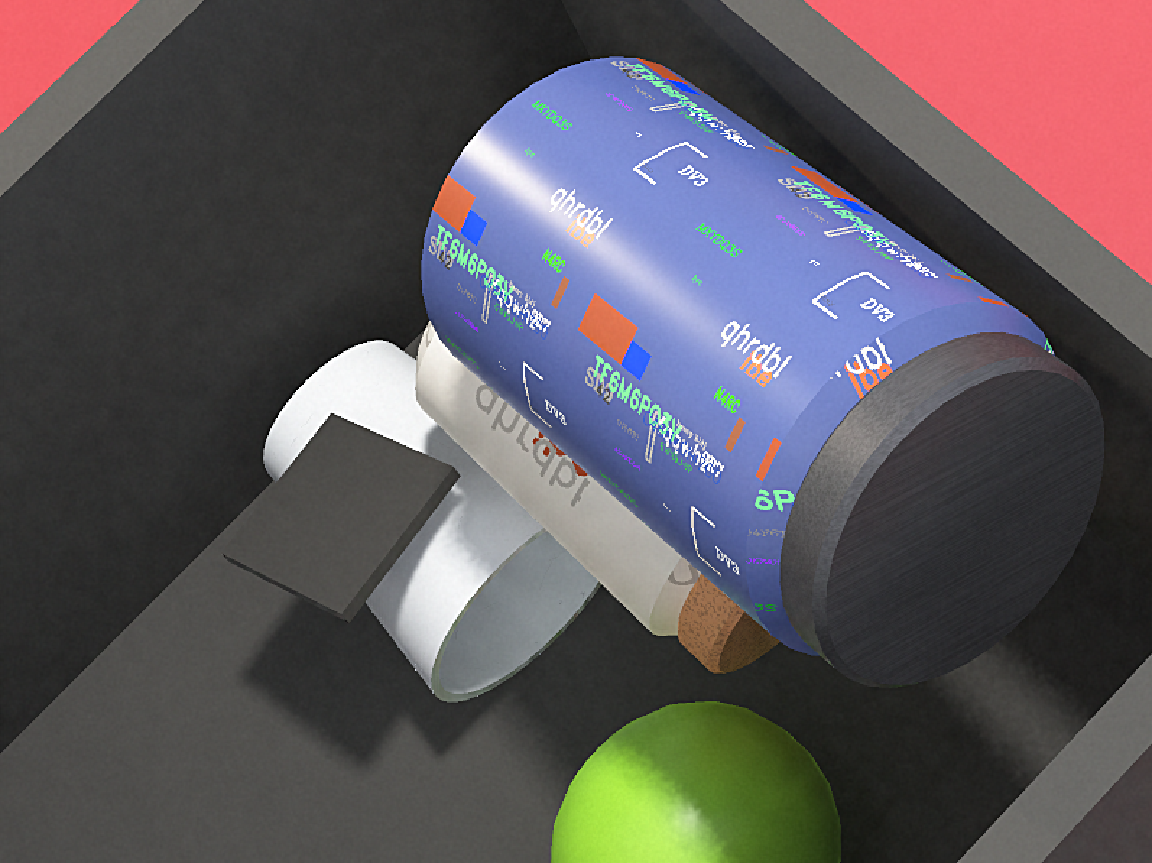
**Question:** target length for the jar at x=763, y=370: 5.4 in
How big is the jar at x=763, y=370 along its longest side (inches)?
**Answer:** Along its longest axis, the jar at x=763, y=370 measures 6.6 in.

